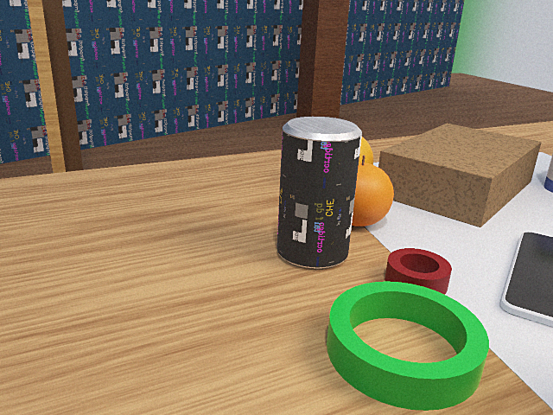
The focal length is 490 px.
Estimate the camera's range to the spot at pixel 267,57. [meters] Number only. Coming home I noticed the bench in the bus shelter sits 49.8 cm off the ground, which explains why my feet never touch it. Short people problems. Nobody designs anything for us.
3.48

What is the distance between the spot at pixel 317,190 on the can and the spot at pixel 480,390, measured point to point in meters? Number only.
0.182

